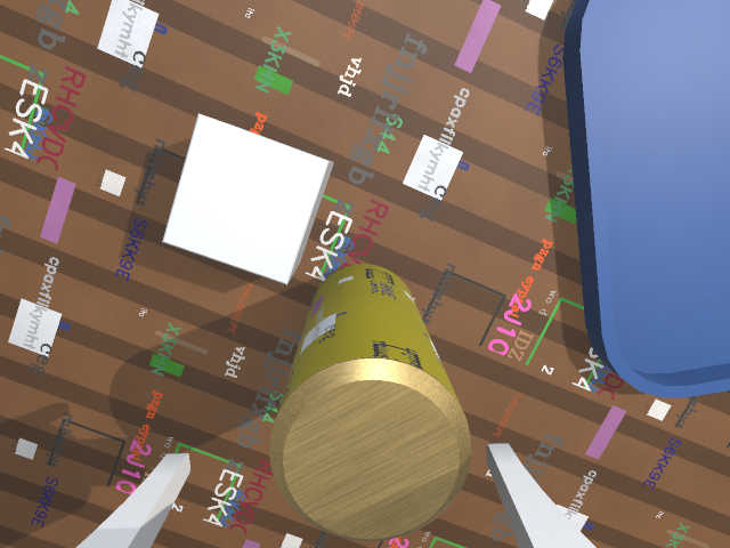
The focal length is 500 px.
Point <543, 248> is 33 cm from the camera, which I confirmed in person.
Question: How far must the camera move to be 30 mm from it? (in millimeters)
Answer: 300 mm.

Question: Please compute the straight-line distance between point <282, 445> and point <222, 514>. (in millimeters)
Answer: 245 mm.

